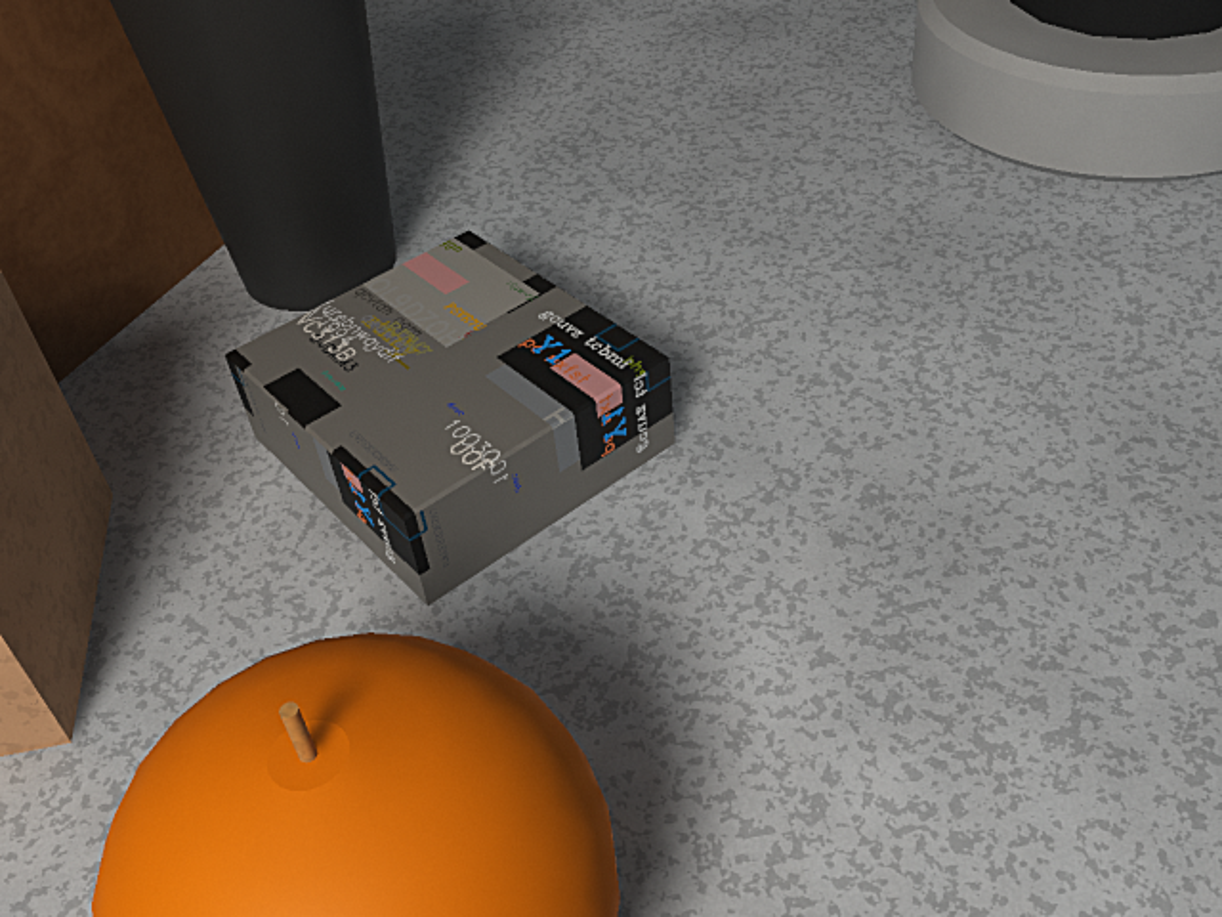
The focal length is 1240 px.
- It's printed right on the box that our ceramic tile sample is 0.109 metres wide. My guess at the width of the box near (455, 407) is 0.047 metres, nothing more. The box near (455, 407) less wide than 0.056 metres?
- no
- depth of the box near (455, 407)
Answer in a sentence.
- The camera sees the box near (455, 407) at a depth of 0.285 metres.
